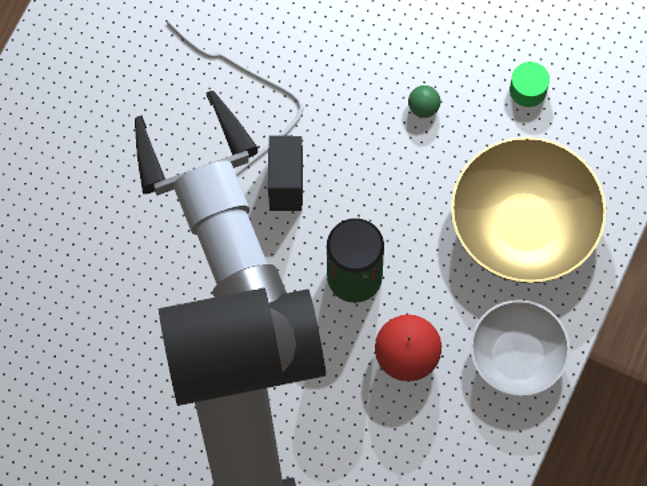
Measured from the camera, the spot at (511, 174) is 2.47 metres away.
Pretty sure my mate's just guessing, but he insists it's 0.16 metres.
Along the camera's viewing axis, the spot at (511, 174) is 2.47 metres out.
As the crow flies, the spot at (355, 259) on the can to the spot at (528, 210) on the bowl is 0.26 metres.
